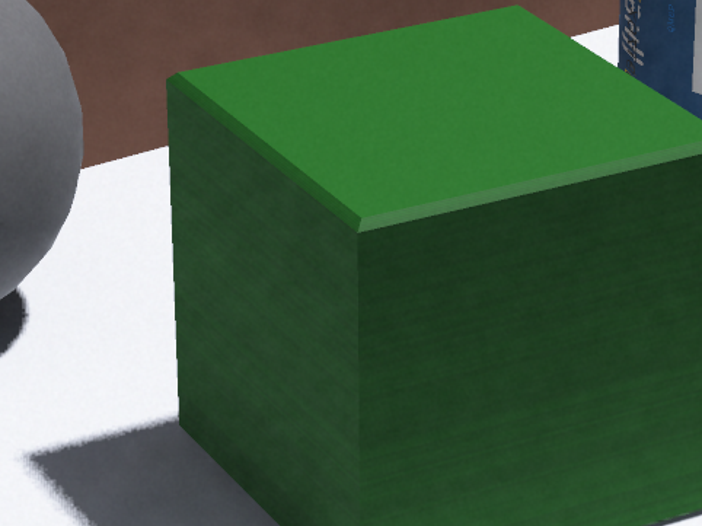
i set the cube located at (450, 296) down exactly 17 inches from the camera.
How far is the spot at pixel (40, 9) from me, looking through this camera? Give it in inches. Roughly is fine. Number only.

22

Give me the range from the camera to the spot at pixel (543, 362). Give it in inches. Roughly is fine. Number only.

17

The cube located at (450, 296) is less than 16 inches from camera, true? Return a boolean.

false

